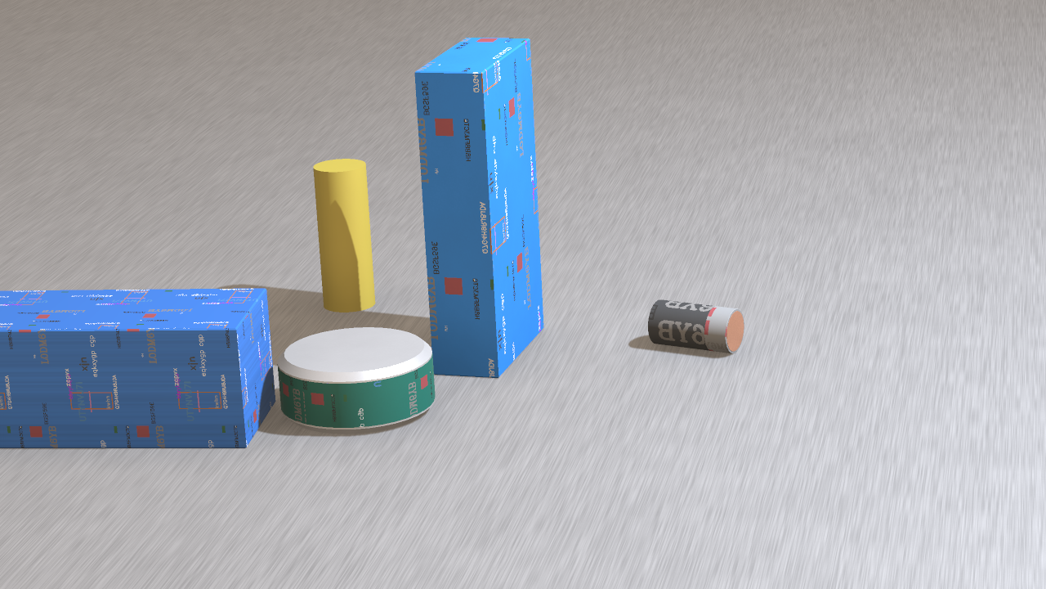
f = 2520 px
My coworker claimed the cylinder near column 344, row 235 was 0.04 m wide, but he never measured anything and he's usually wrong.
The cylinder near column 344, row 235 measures 0.03 m across.
